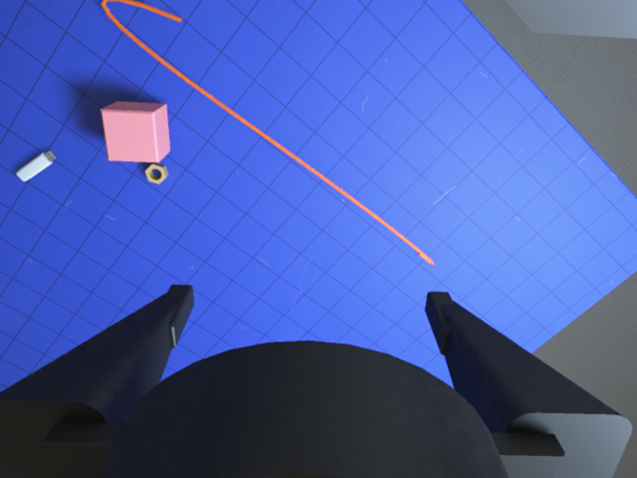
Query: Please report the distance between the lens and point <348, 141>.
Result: I'd say 40.9 cm.
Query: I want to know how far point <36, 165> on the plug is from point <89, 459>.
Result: Roughly 37.6 cm.
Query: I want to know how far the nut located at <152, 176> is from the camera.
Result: Close to 40.9 cm.
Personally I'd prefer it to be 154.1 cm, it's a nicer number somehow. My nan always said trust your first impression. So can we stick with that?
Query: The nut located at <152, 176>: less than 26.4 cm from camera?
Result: No
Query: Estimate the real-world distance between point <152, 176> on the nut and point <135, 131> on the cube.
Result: Looks like 5.9 cm.
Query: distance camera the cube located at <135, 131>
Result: The cube located at <135, 131> sits about 35.7 cm away.
